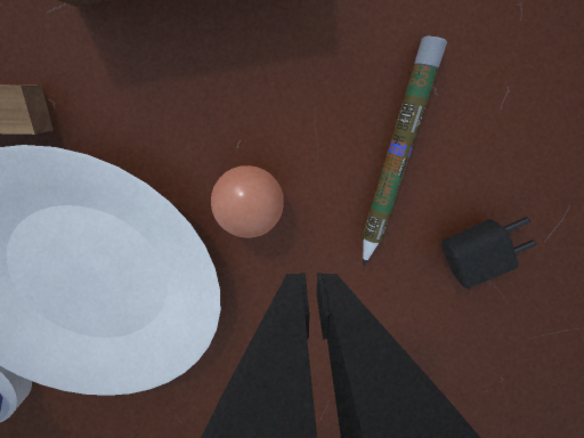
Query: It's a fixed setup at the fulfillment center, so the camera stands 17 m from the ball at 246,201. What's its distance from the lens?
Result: Roughly 17.1 cm. The 17 m figure must have the wrong number or unit.
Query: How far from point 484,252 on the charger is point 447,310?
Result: About 6.9 cm.
